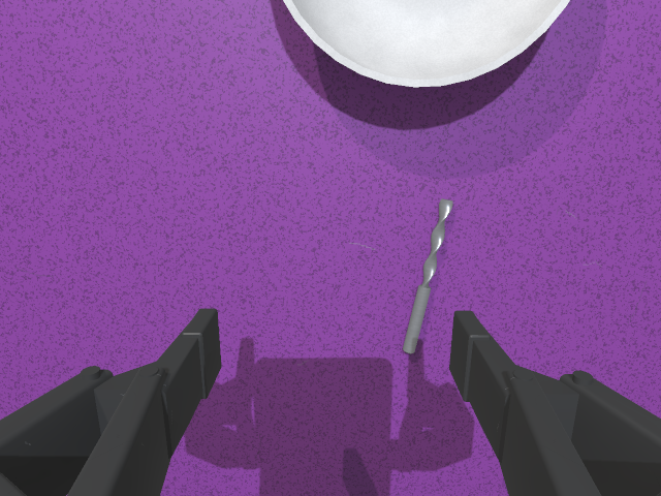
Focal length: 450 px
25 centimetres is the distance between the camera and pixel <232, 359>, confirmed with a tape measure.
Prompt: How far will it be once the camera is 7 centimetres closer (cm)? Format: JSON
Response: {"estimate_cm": 18}

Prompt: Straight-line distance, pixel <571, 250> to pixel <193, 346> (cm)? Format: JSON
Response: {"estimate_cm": 19}

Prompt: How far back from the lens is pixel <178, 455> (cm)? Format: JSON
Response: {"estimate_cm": 27}

